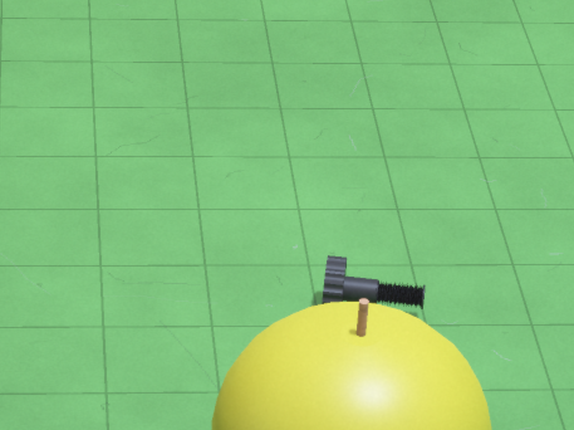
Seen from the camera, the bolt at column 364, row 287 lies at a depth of 71 cm.
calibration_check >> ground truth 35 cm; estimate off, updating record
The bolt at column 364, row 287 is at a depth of 35 cm.
